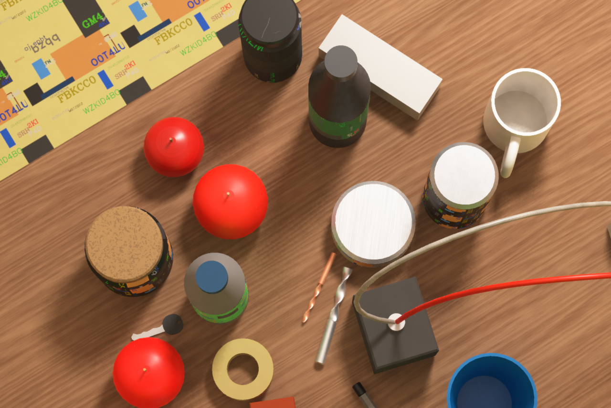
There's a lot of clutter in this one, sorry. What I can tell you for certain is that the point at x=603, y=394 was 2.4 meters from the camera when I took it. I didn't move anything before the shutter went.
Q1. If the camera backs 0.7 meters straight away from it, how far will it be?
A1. 3.1 meters.

